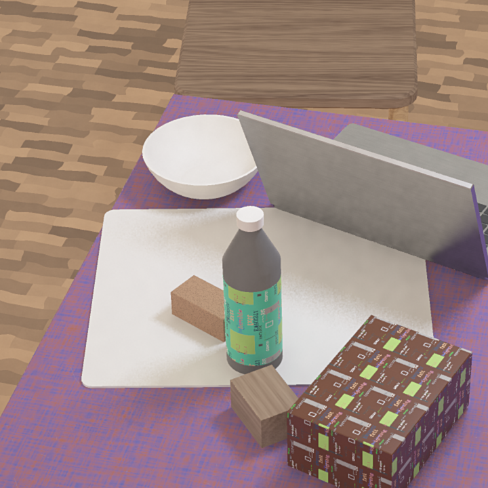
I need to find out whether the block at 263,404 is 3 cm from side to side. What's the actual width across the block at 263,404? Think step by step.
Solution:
Distance from the camera ≈ 190.8 cm
Edge pixels: (242, 421), (289, 386)
Span in pixels = √((289 − 242)² + (421 − 386)²) = 59 px
Focal length ≈ 1700 px
Real span = distance from the camera × span in pixels ÷ focal length = 190.8 × 59 ÷ 1700 = 6.6 cm
